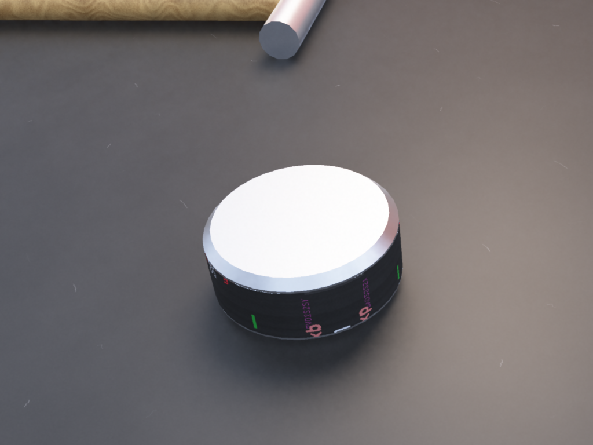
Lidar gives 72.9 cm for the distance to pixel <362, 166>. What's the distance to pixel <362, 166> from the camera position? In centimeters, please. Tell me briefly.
From what you told me, 72.9 cm.
